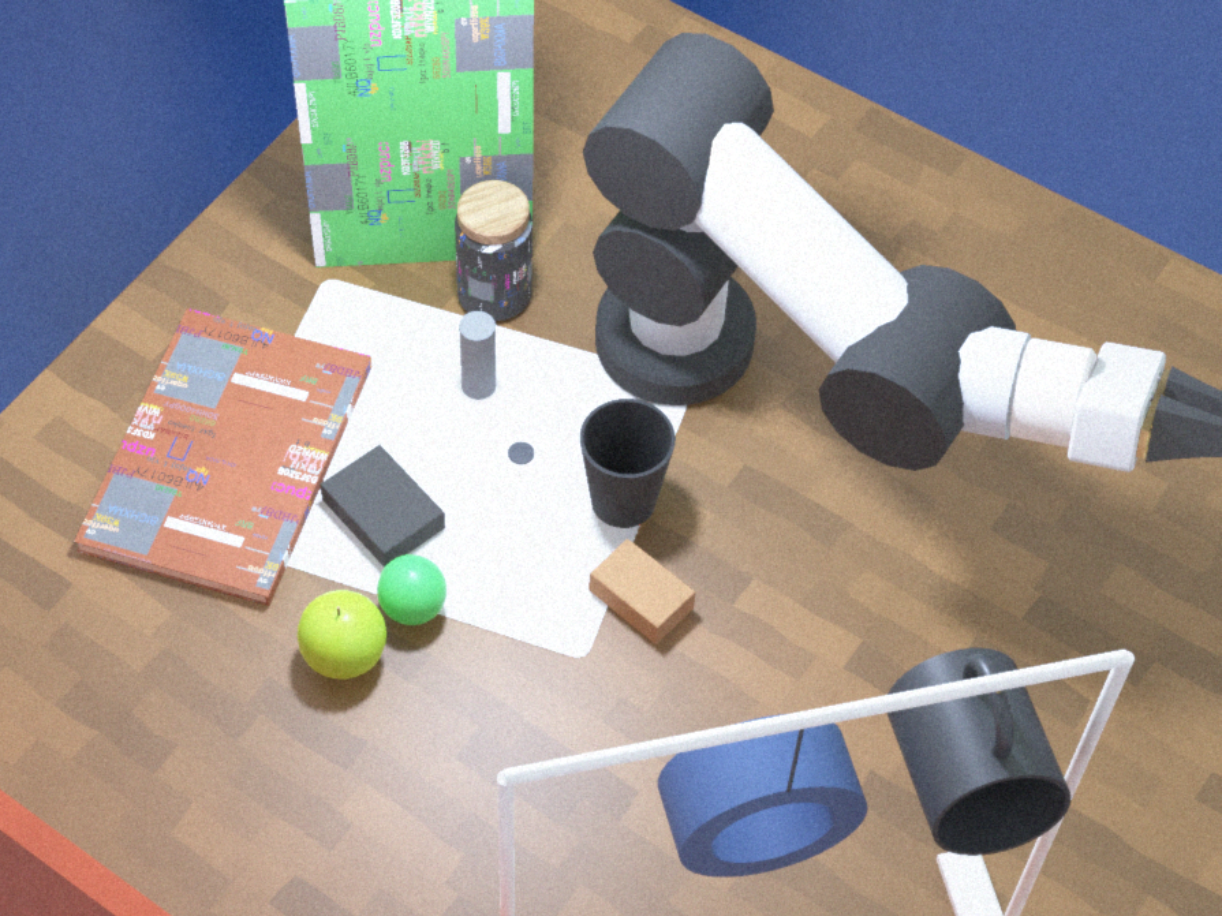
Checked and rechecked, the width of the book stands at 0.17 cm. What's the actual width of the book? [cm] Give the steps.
0.17 cm can't be right, so I'll go by the picture.
Distance from the camera ≈ 191.7 cm
Opposite edges: (135, 415), (317, 493)
Size in the image = sqrt((317 - 135)^2 + (493 - 415)^2) = 198 px
Focal length ≈ 2380 px
True size = distance from the camera * size in the image / focal length = 191.7 * 198 / 2380 = 15.9 cm
